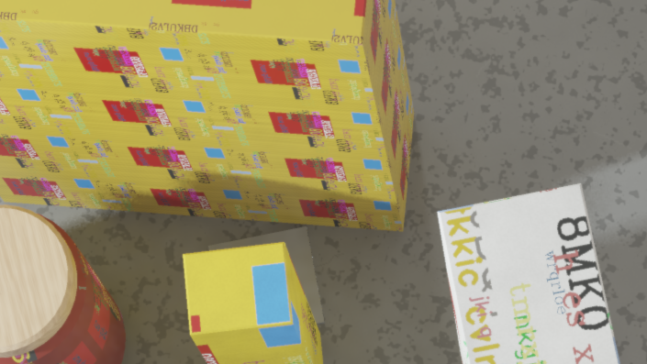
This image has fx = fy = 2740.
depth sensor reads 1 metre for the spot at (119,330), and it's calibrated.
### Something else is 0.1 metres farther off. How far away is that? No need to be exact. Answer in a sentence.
It works out to 1.1 metres.

